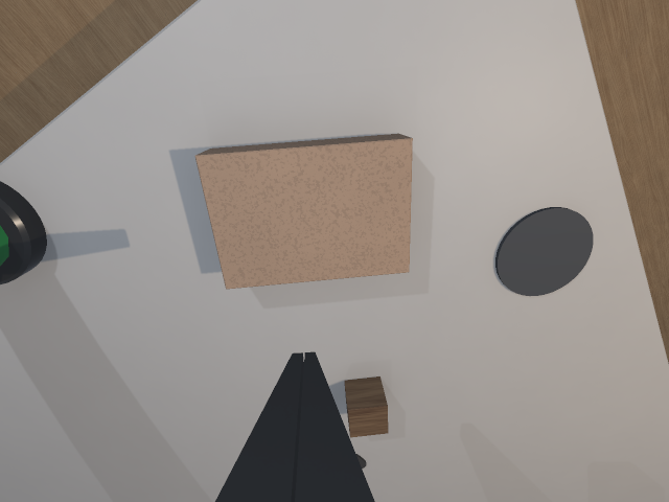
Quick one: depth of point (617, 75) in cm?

About 86.3 cm from the camera.

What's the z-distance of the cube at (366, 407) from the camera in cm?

It's 32.8 cm away.

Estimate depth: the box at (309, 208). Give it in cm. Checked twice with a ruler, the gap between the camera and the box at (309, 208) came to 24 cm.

The depth is 24 cm.

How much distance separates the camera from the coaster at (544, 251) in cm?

It's 30.8 cm away.

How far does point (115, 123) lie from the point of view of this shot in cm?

The depth is 24.6 cm.

